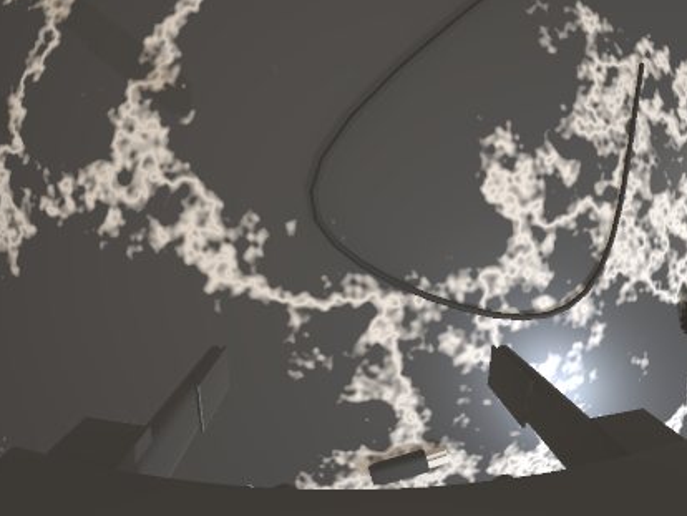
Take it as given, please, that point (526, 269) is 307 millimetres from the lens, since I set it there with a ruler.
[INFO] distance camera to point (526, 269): 307 millimetres.
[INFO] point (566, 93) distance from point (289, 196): 224 millimetres.
